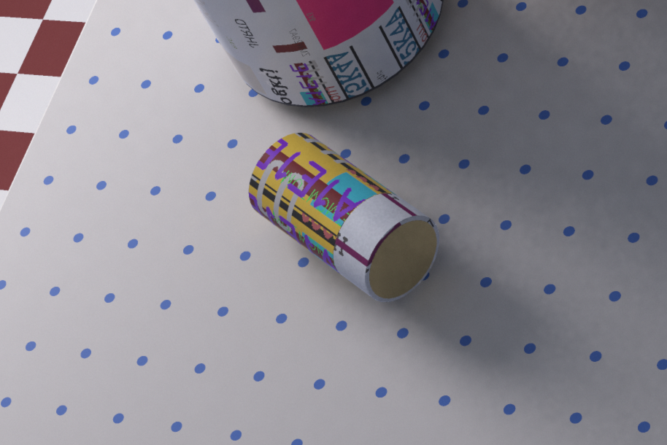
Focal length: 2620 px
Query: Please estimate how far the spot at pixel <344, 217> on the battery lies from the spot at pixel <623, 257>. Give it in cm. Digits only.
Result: 7.4
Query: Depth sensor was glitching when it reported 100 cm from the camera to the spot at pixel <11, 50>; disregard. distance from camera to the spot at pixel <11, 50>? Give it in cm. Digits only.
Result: 178.8
